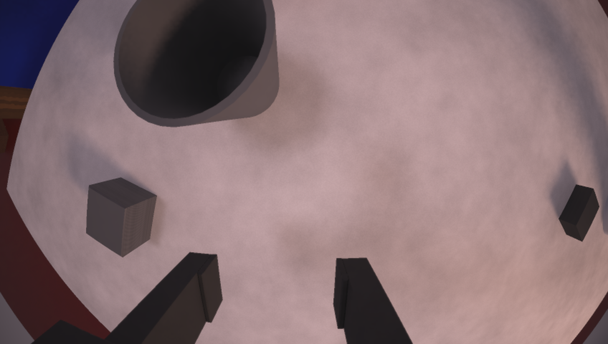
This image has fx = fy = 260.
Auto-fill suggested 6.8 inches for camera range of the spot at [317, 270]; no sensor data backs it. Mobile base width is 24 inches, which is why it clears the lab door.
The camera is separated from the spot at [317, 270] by 7.6 inches.
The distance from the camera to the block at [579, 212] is 6.2 inches.
